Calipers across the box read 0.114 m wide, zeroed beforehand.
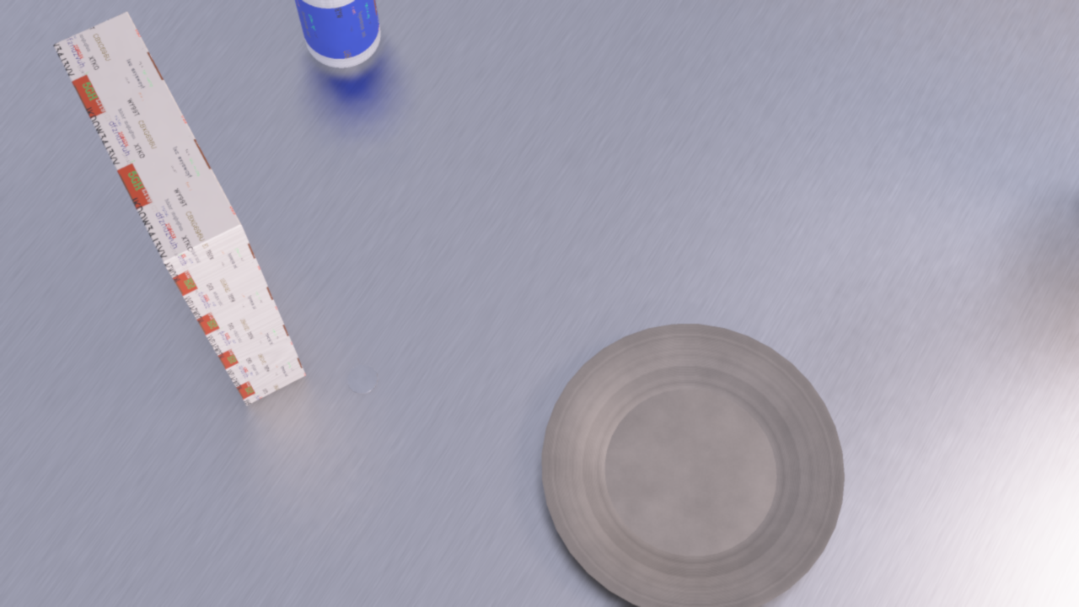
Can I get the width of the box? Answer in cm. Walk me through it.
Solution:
True size = 11.4 cm, as given
So the width is 11.4 cm.
